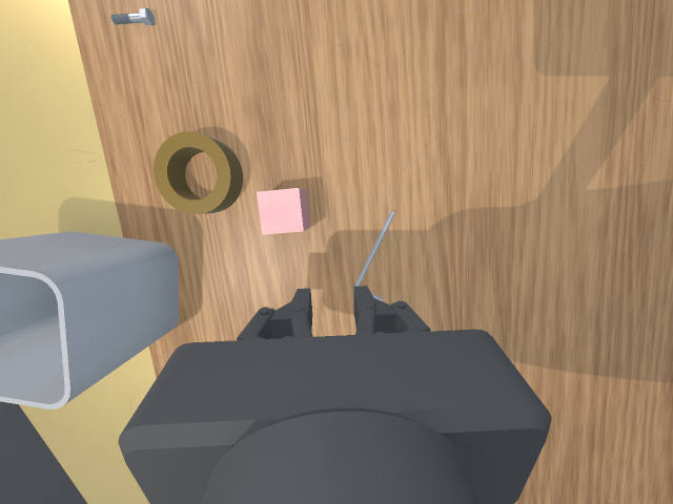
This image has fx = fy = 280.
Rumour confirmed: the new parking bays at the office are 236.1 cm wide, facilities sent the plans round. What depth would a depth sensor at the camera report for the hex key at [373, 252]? Approximately 19.2 cm.
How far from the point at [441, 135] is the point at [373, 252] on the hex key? Approximately 8.5 cm.
